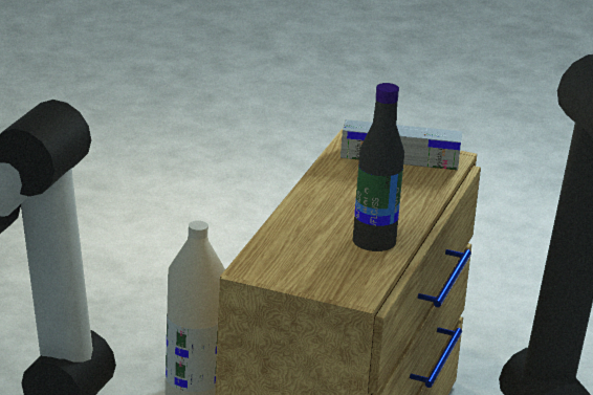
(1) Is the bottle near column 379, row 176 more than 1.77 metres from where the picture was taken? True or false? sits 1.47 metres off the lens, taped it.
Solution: False.
